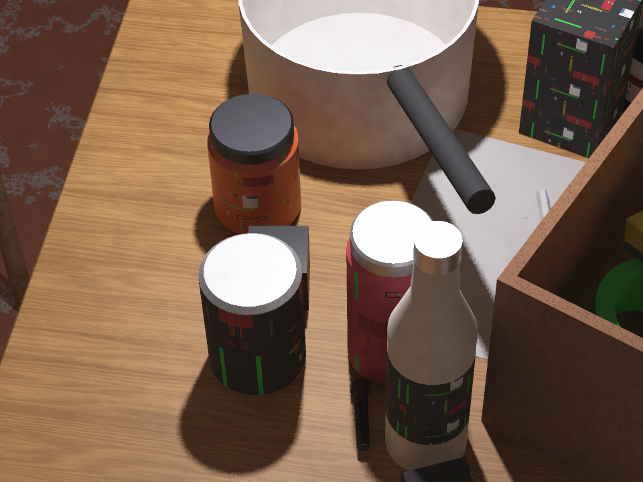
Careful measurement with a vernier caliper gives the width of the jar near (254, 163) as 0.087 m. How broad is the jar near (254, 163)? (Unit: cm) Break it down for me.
Actual size = 8.7 cm (from the question)
There's nothing to calculate: the width is 8.7 cm.
